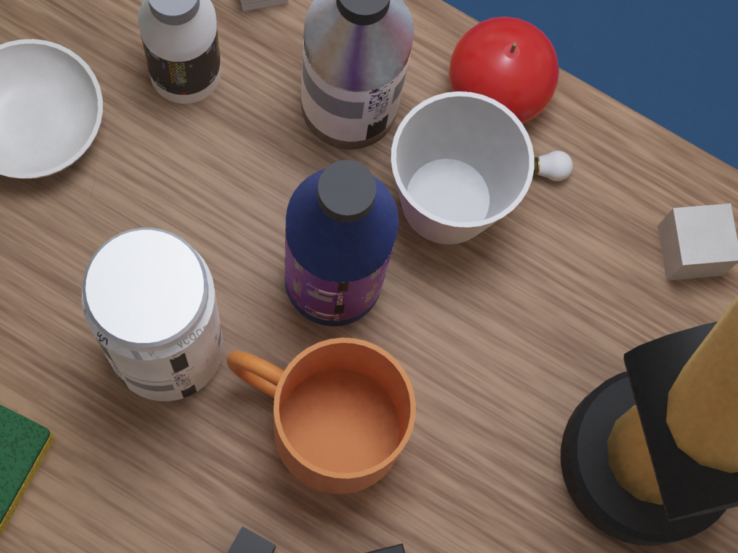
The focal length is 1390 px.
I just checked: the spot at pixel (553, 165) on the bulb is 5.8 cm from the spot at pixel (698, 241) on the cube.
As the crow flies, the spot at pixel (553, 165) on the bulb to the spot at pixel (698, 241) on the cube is 5.8 cm.
